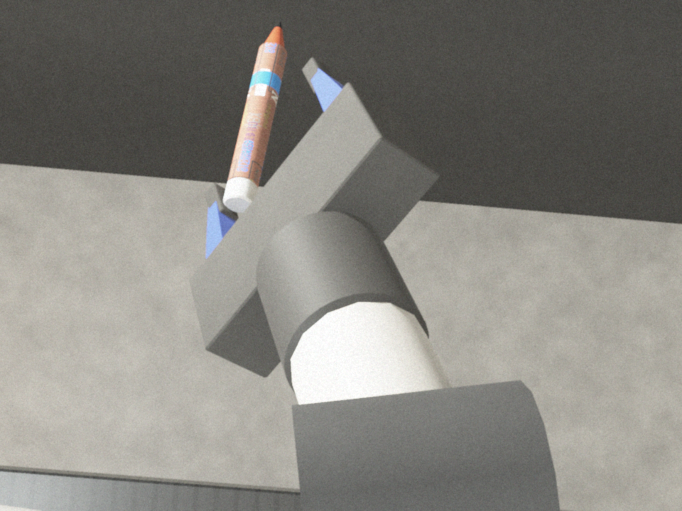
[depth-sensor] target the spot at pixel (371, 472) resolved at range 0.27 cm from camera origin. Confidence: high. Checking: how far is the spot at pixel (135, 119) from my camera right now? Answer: Roughly 123.7 cm
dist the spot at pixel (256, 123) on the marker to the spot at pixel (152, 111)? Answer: Roughly 67.2 cm
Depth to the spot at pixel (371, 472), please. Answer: About 30.8 cm, going by the photo. Is 0.27 cm a typo?
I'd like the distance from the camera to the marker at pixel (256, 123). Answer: Roughly 54.2 cm
